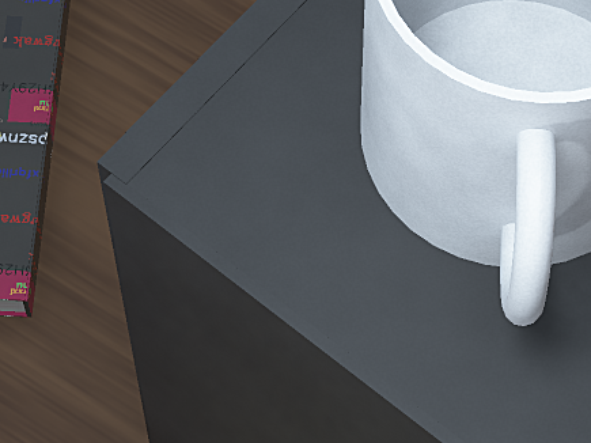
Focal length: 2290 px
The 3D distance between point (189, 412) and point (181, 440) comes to 1.5 inches.
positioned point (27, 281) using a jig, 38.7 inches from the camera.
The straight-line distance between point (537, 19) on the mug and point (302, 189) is 3.5 inches.
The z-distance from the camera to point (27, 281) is 38.7 inches.
